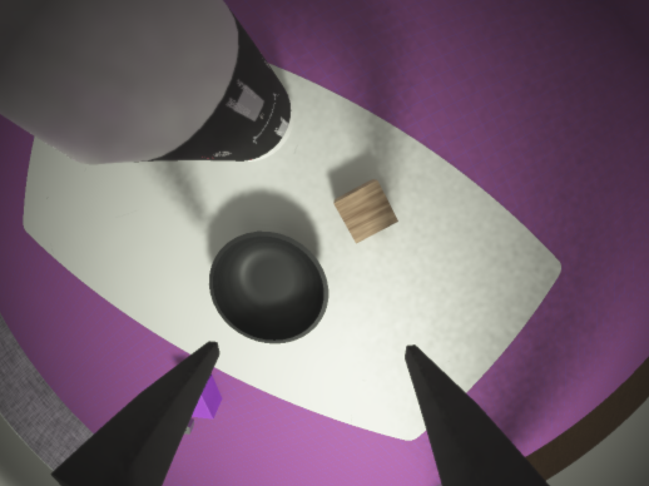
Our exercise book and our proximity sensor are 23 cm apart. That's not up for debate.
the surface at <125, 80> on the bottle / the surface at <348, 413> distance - 29 cm
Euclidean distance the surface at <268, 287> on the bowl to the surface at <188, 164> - 11 cm
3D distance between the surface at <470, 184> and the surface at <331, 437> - 28 cm
